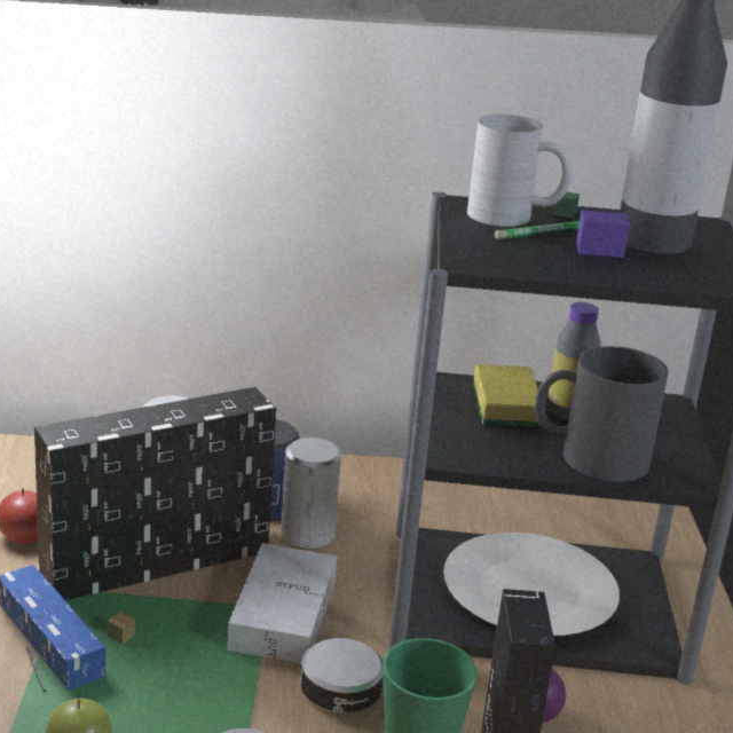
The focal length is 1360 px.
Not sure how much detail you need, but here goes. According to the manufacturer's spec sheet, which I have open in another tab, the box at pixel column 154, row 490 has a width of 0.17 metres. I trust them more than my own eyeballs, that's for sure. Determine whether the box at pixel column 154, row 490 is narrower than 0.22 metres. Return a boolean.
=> true
